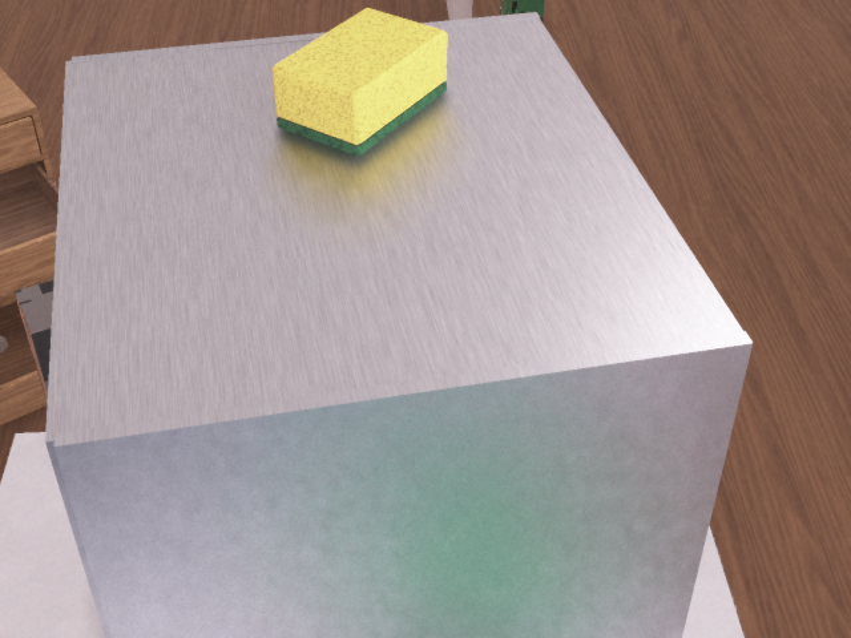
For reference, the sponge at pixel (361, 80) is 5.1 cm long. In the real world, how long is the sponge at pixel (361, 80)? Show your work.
Physical size = 5.1 cm (as stated)
No estimate is needed, so the answer is 5.1 cm.
